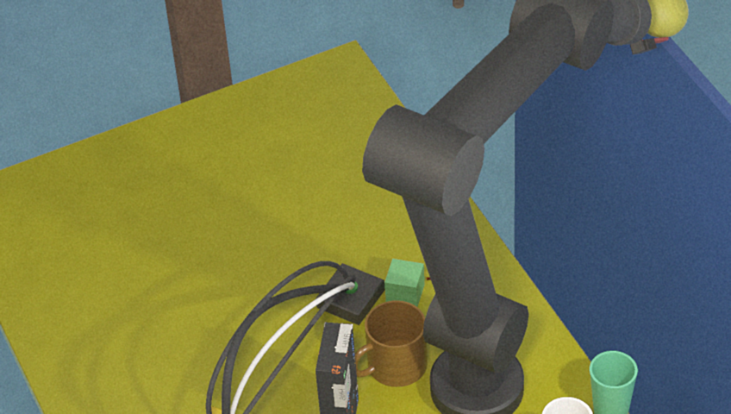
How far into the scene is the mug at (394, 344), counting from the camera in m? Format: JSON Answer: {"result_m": 3.08}
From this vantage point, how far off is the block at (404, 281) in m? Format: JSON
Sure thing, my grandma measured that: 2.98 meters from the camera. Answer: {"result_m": 2.98}
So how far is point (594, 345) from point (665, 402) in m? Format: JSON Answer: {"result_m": 0.25}
